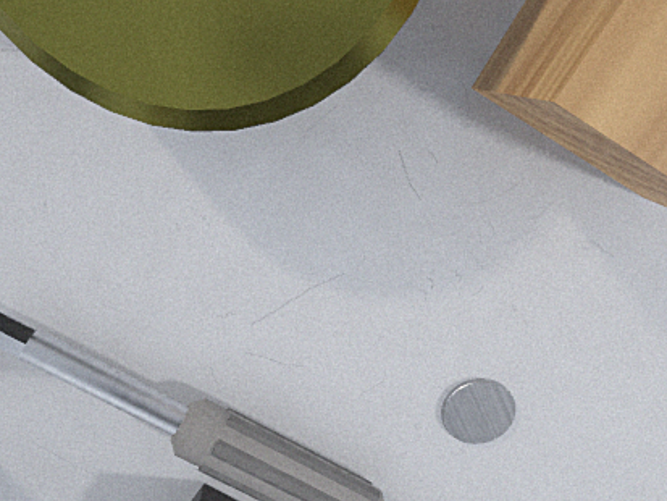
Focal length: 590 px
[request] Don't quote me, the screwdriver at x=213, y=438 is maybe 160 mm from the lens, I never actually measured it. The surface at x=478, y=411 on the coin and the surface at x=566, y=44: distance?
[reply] 99 mm
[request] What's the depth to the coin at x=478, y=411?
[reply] 159 mm
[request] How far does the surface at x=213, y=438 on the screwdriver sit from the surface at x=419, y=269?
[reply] 67 mm
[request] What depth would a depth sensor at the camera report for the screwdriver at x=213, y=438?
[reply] 144 mm
